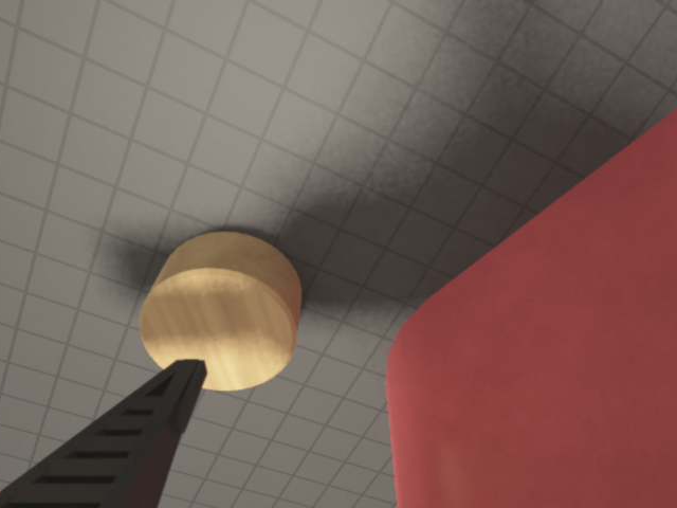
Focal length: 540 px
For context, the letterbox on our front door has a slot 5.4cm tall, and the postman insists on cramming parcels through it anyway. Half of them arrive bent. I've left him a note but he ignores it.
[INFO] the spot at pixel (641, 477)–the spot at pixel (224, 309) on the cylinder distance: 9.3cm
